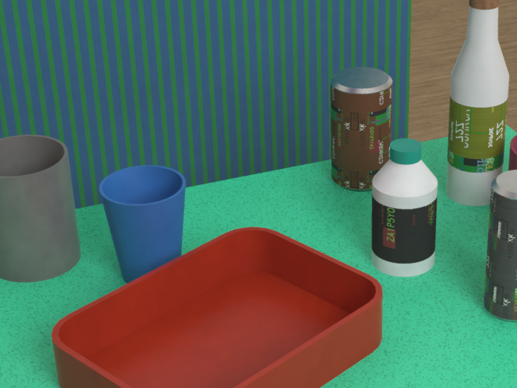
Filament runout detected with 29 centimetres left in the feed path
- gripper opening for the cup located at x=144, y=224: 7.1 centimetres.
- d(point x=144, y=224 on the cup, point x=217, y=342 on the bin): 13.2 centimetres.
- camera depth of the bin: 110.8 centimetres.
